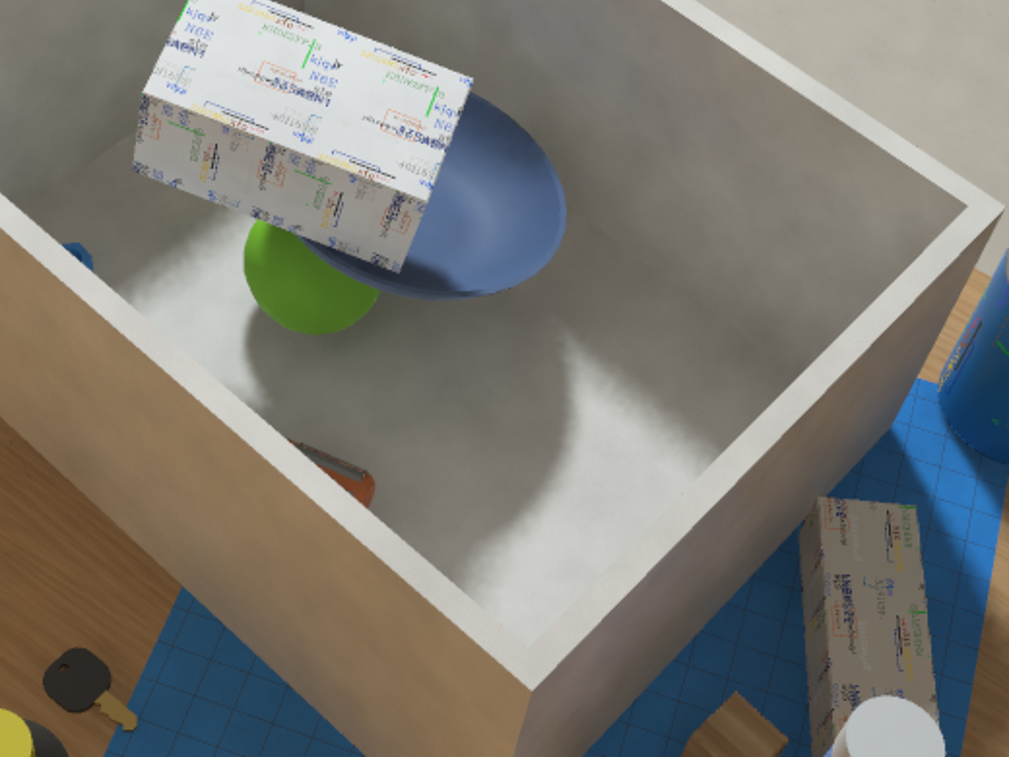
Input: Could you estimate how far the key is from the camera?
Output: 79.8 cm.
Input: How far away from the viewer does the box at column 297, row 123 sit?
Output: 76.4 cm.
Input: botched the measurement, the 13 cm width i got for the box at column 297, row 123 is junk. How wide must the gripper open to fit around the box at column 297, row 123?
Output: 12.3 cm.
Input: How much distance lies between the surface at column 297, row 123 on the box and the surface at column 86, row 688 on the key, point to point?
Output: 25.7 cm.
